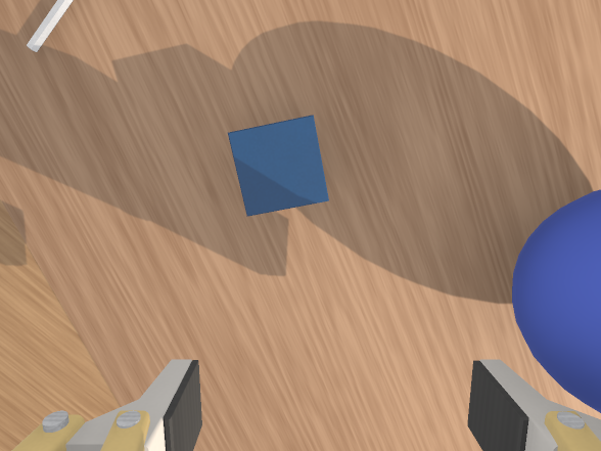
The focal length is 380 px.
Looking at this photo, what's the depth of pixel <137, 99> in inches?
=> 5 in.
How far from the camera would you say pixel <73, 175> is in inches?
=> 5.3 in.
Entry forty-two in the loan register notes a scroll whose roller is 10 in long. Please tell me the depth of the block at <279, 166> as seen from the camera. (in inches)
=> 4.2 in.
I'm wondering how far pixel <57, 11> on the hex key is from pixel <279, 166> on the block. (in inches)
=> 3.5 in.
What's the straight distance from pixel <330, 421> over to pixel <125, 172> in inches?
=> 5 in.
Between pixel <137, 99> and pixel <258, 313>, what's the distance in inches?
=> 3.5 in.
